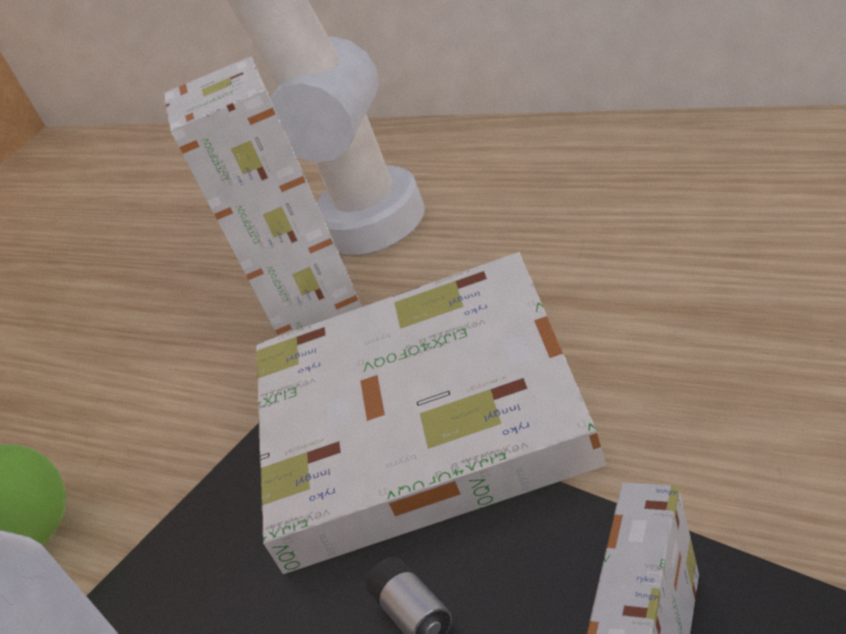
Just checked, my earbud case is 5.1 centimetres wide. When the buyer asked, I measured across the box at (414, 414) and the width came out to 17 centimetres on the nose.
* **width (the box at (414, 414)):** 17 centimetres
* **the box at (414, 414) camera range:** 53.3 centimetres
